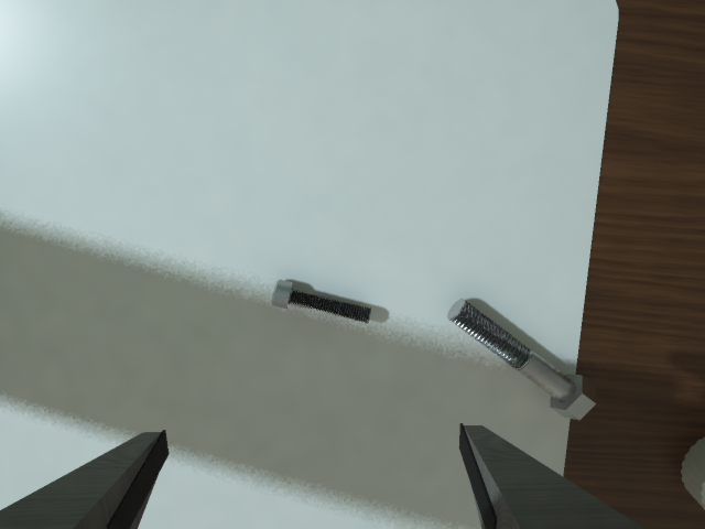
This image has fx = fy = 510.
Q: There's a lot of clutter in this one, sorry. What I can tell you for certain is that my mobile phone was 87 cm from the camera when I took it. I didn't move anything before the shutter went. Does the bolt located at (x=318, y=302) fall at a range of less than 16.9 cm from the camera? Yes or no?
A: No.
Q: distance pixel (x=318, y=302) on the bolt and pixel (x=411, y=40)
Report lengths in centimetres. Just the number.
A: 11.8
